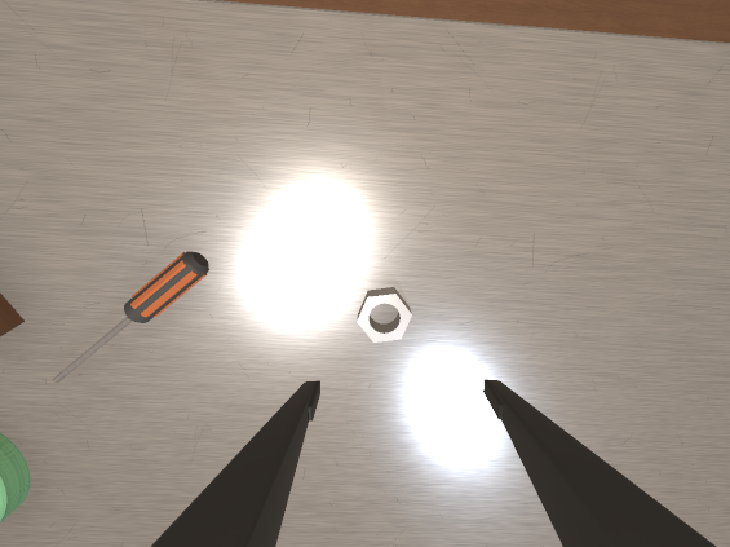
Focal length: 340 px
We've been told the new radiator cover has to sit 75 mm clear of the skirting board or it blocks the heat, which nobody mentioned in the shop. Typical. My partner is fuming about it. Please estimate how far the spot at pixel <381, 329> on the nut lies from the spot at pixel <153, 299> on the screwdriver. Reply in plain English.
It comes to 148 mm.

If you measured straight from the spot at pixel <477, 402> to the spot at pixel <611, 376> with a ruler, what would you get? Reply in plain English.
Around 103 mm.

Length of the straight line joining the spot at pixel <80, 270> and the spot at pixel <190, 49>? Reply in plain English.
162 mm or so.

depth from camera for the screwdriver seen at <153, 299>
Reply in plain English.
222 mm from the camera.

